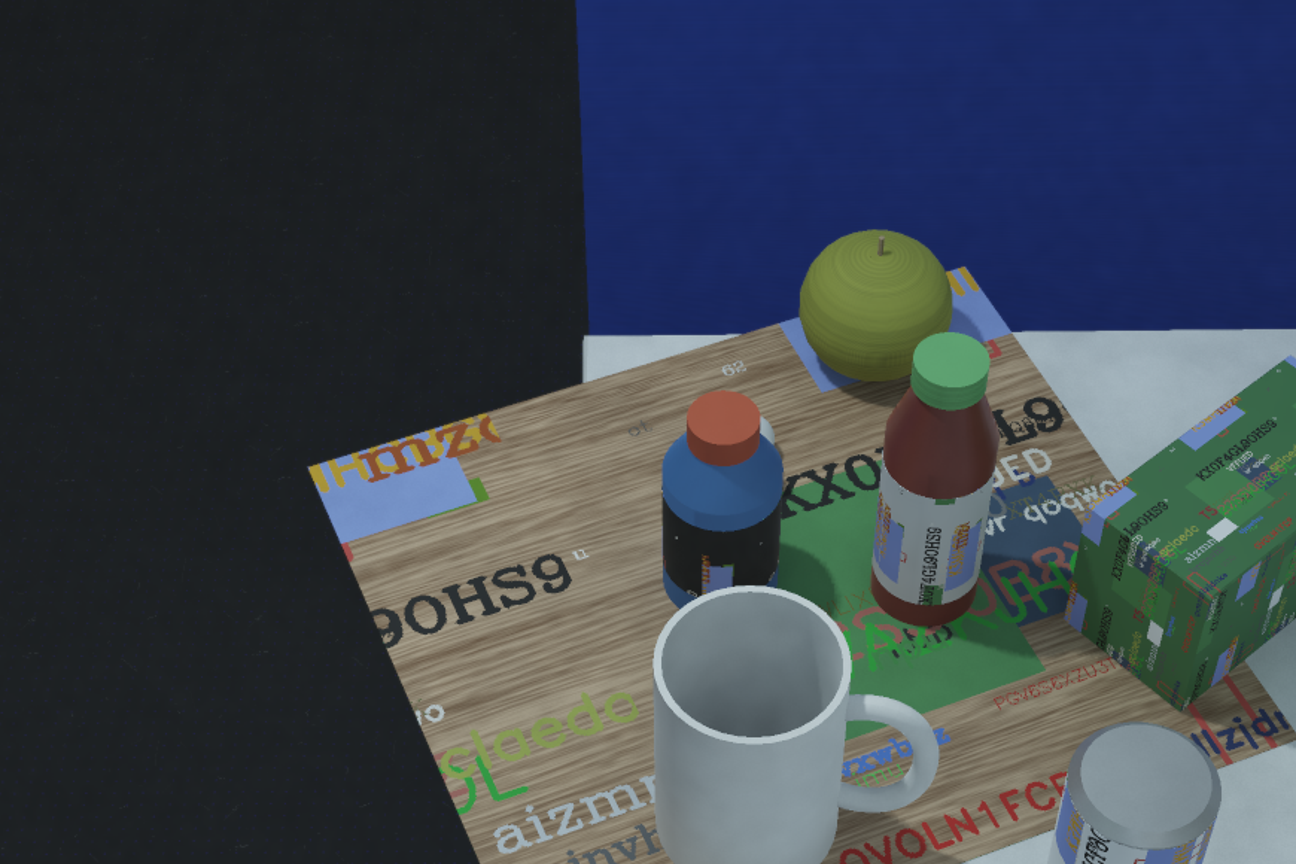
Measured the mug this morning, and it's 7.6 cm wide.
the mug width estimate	7.6 cm.
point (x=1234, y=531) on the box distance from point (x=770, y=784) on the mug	17.9 cm.
